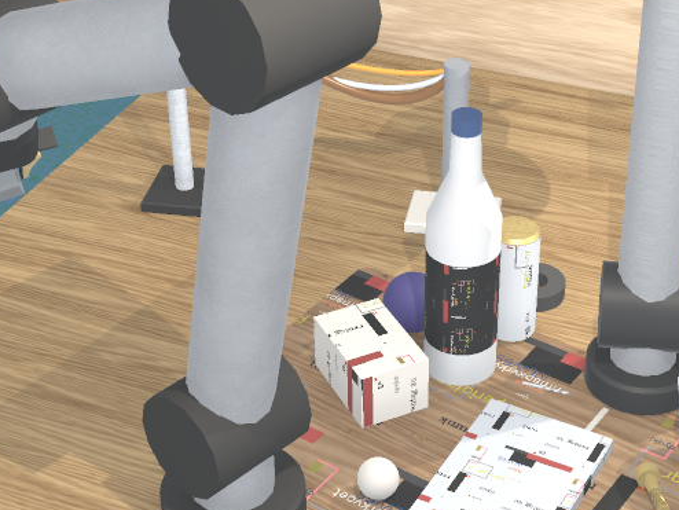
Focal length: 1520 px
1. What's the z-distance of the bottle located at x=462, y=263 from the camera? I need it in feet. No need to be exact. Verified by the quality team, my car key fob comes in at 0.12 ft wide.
5 ft
